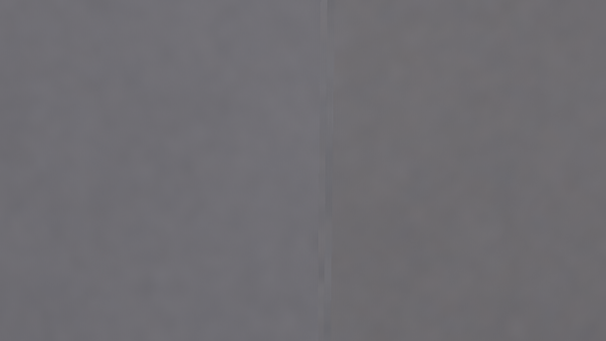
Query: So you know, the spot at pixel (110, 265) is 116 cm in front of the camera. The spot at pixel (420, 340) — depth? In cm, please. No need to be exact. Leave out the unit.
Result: 112
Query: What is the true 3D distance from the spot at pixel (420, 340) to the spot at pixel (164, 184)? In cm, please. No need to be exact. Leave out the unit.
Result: 13
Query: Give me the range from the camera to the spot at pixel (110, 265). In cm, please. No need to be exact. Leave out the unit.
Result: 116
